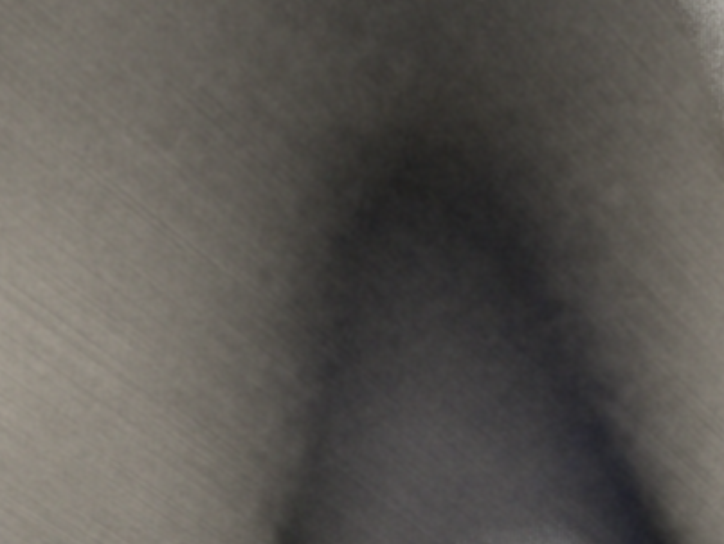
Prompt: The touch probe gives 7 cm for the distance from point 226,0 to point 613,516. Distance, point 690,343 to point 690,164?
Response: 2 cm.

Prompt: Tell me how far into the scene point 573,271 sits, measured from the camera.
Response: 9 cm.

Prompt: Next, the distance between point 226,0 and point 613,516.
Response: 7 cm.

